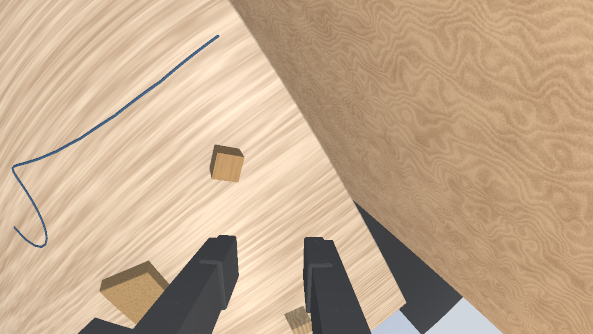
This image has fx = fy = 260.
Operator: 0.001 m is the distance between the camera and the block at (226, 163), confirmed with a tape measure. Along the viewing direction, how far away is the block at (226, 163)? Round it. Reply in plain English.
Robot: Roughly 0.25 m. The 0.001 m figure must have the wrong number or unit.
